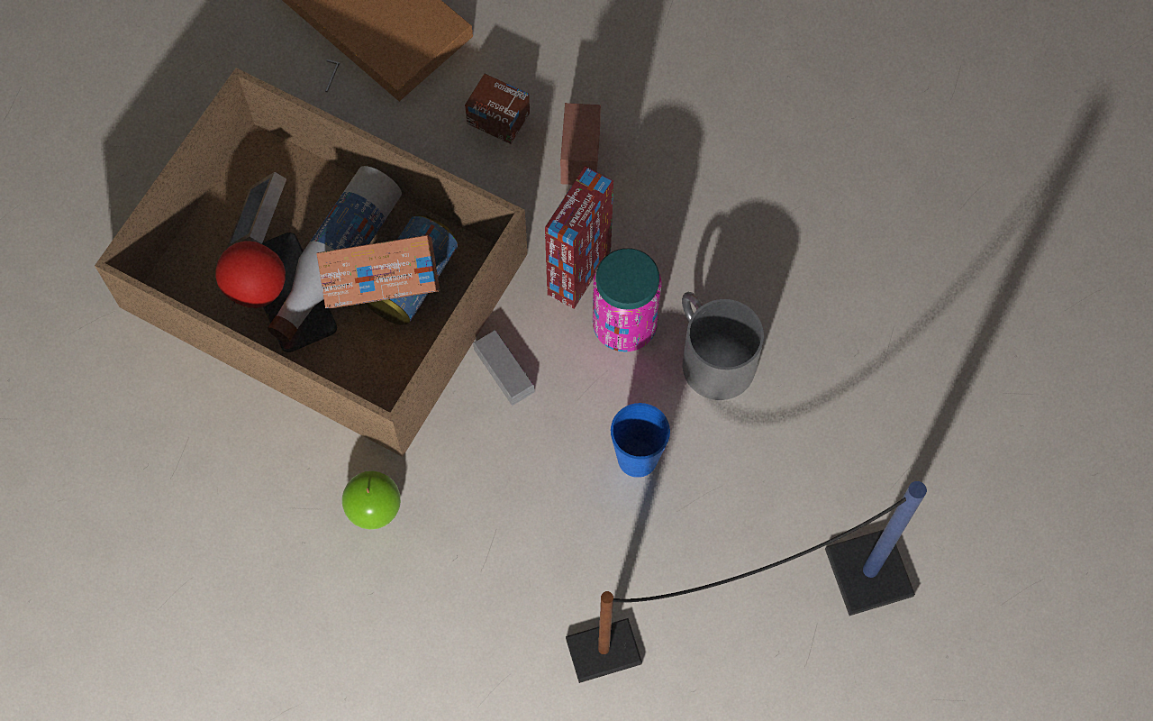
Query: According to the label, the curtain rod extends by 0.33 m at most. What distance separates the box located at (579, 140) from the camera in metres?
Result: 2.15 m.
